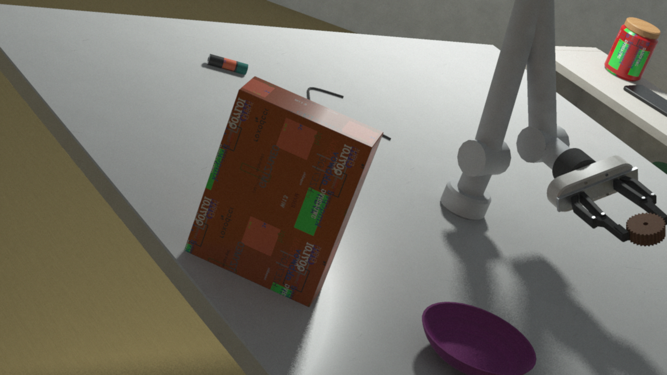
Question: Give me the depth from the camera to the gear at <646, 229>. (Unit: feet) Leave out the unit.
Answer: 6

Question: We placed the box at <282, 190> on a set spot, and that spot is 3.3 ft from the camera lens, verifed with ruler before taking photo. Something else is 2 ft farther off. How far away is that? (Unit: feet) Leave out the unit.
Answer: 5.3

